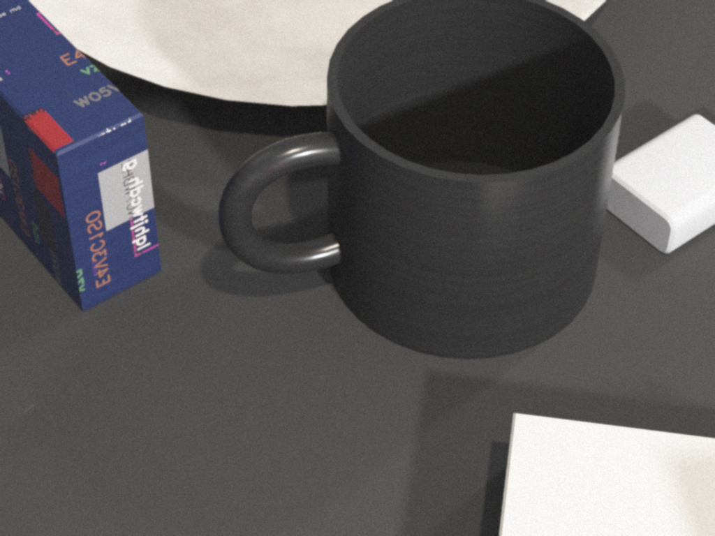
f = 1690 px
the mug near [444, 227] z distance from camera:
0.484 m
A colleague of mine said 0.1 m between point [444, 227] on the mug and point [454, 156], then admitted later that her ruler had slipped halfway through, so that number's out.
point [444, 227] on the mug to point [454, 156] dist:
0.098 m
